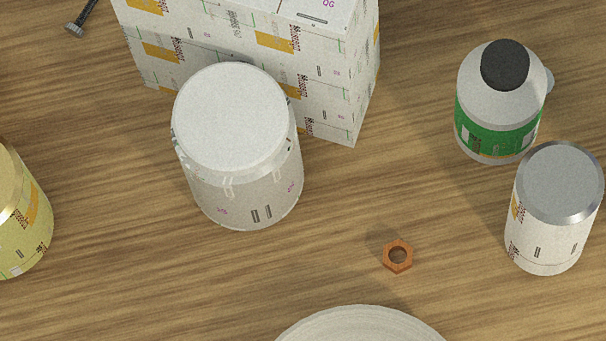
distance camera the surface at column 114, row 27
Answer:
125.4 centimeters.
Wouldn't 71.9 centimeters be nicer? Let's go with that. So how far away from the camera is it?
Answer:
125.4 centimeters.
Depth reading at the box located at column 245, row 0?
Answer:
102.7 centimeters.
